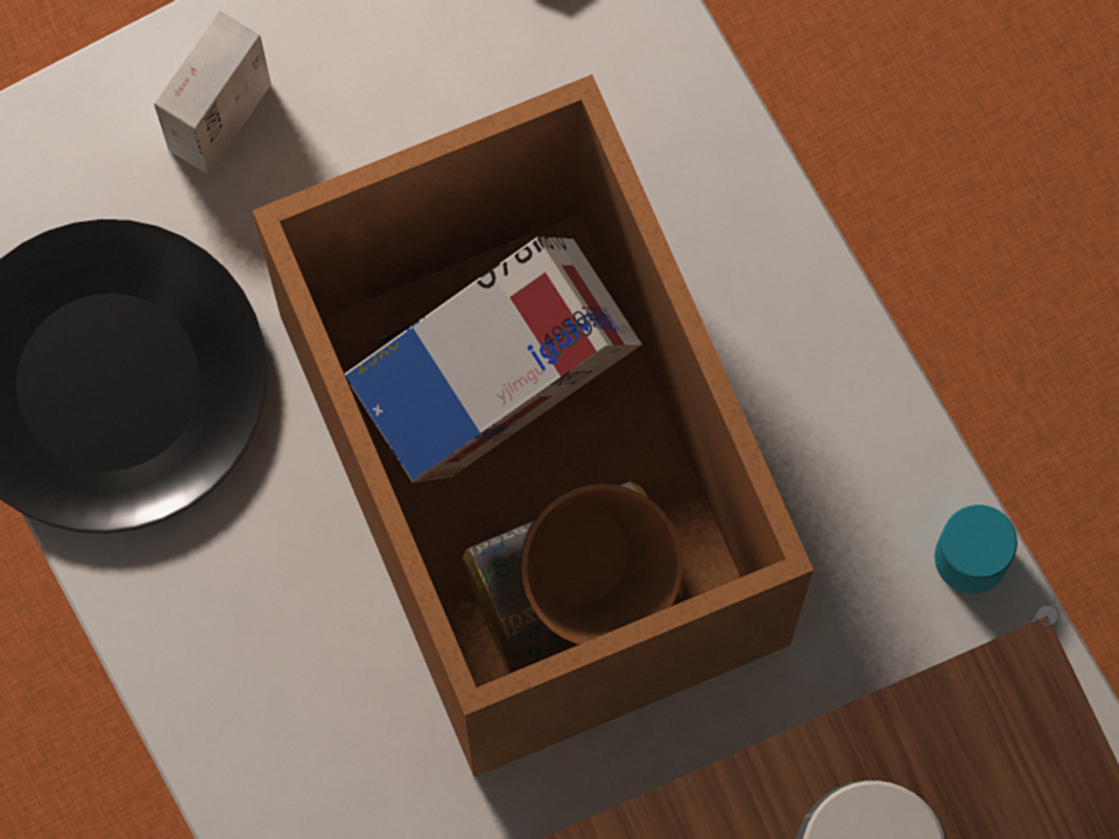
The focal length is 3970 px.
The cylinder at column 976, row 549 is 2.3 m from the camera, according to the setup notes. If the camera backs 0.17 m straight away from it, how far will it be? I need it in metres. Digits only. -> 2.47
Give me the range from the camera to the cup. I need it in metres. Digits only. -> 2.26
